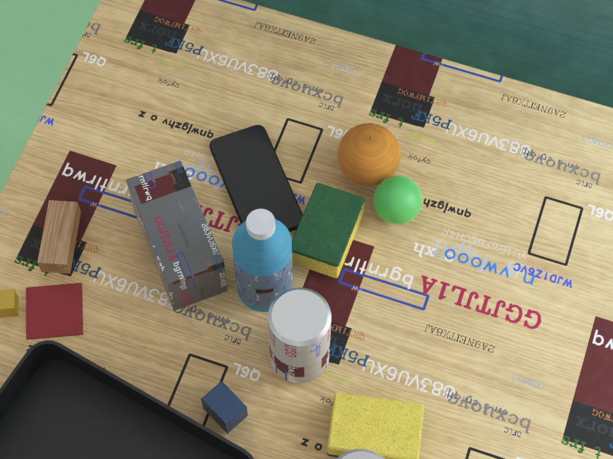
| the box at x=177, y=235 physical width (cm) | 7 |
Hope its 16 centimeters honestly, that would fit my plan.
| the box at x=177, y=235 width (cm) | 7 |
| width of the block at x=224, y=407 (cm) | 5 |
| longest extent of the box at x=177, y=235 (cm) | 16 |
